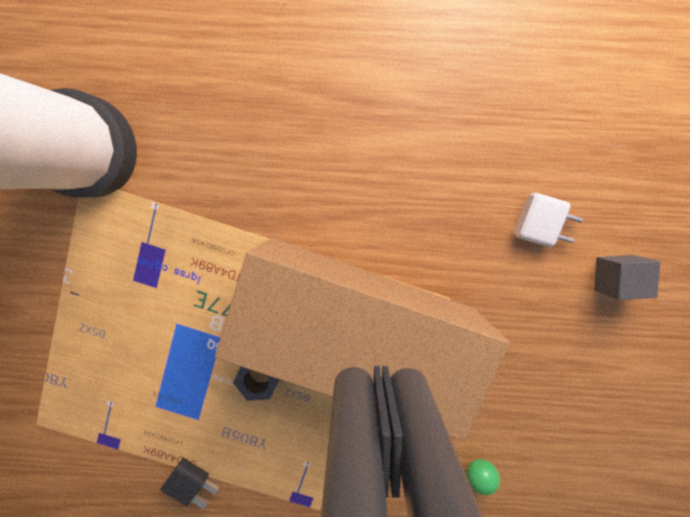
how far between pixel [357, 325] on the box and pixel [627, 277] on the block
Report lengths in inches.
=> 9.2 inches.
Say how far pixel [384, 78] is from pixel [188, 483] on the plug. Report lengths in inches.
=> 17 inches.
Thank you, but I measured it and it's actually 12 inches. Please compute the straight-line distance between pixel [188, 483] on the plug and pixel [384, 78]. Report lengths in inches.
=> 12 inches.
